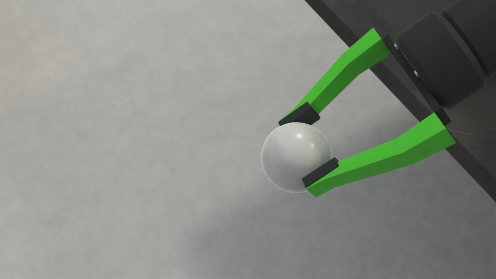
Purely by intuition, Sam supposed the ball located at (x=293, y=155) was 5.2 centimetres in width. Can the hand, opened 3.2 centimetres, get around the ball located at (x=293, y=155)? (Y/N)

N

